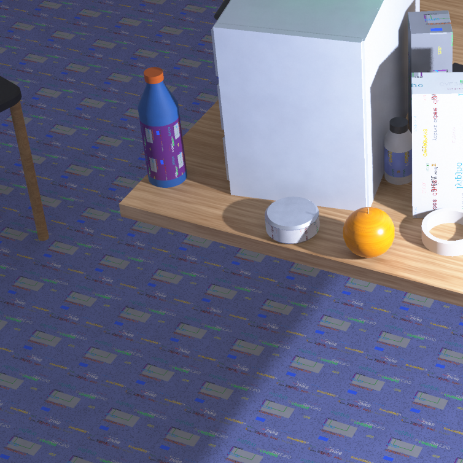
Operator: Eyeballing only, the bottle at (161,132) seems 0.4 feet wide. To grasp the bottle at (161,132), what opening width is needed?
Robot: That'd be about 0.2 feet.
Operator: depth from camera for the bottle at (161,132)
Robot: Depth: 7.2 feet.
